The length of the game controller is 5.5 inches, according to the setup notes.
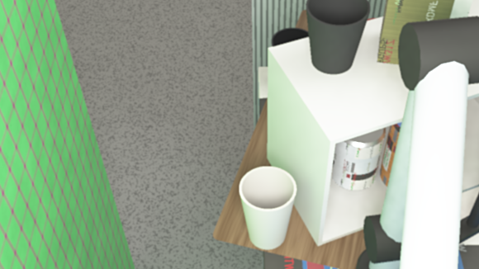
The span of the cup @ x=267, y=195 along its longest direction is 4.8 inches.
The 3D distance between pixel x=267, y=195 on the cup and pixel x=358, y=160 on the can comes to 5.7 inches.
